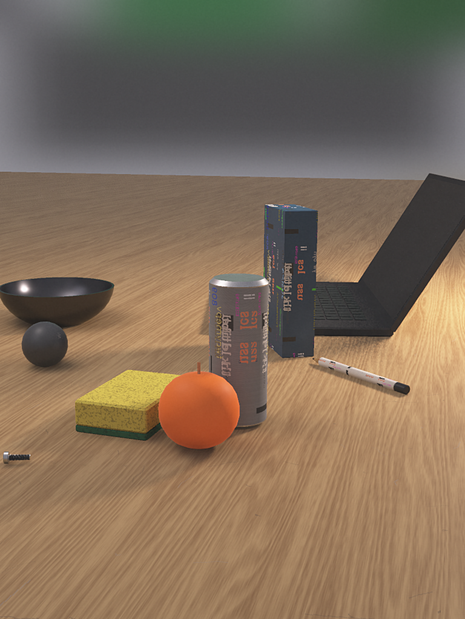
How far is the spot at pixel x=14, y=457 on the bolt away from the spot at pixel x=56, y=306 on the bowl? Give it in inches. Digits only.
18
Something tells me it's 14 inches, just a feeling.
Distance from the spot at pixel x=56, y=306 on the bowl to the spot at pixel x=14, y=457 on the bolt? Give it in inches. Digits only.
18
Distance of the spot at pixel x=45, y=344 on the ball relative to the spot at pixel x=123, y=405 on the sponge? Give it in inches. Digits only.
9
